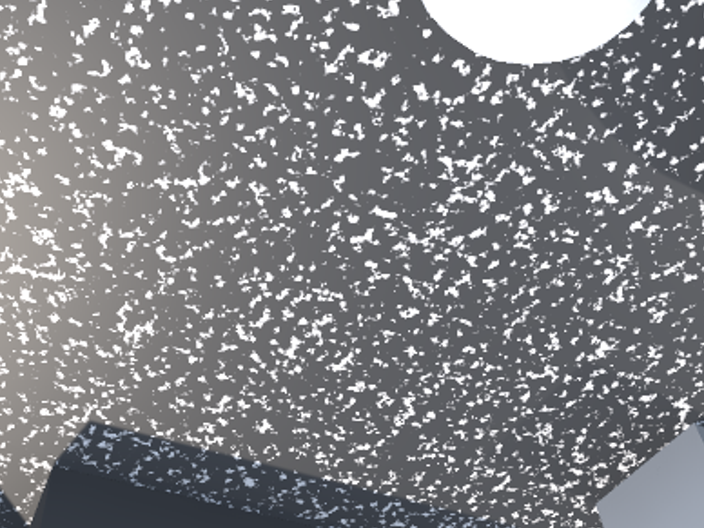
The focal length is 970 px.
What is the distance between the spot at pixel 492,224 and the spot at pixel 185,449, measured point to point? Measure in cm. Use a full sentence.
A straight line from the spot at pixel 492,224 to the spot at pixel 185,449 would be 10.5 cm long.
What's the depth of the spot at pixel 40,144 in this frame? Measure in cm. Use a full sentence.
The distance from the camera to the spot at pixel 40,144 is 20.2 cm.
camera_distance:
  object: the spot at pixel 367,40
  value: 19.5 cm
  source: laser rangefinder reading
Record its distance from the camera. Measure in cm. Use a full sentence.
The spot at pixel 367,40 has a depth from the camera of 19.5 cm.
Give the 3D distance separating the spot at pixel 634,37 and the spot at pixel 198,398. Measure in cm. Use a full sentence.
The straight-line distance between the spot at pixel 634,37 and the spot at pixel 198,398 is 13.4 cm.
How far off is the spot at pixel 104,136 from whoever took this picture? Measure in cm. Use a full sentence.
The camera sees the spot at pixel 104,136 at a depth of 20.2 cm.
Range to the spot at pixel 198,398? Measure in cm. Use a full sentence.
Along the camera's viewing axis, the spot at pixel 198,398 is 25.1 cm out.
